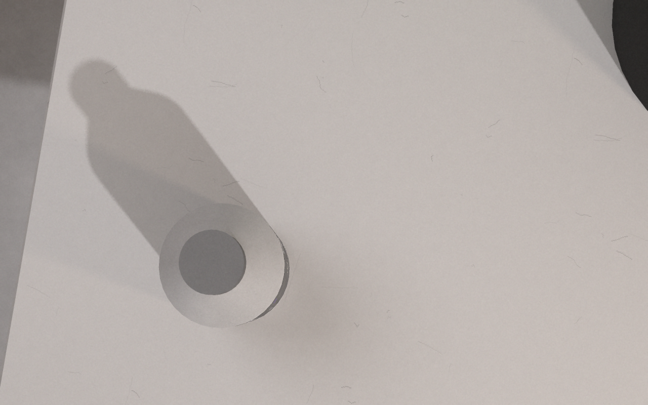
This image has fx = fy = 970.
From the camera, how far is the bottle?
44.6 centimetres

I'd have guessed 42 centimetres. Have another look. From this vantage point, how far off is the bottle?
44.6 centimetres

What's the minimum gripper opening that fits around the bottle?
6.2 centimetres

